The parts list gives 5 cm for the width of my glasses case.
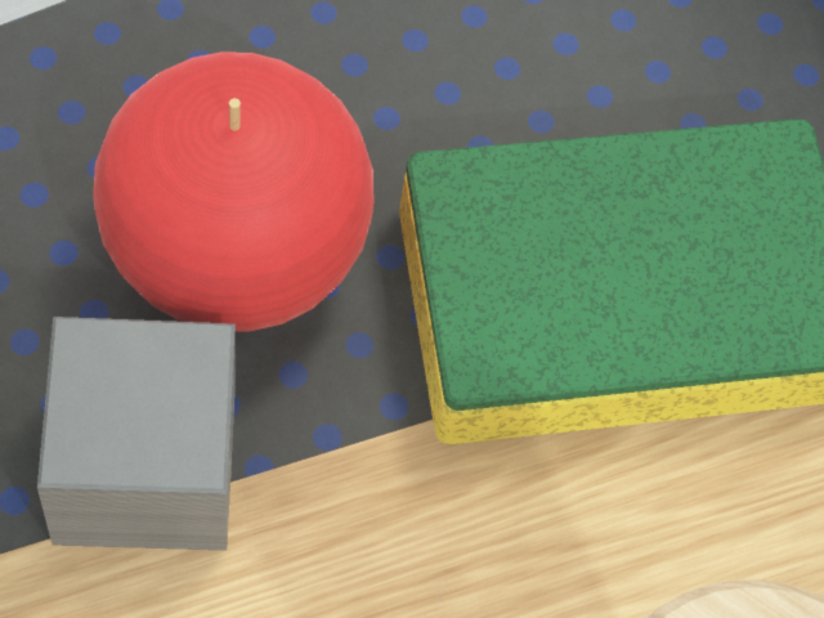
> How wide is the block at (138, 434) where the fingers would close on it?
4.3 cm, roughly.
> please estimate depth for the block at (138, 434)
The block at (138, 434) sits about 43.9 cm away.
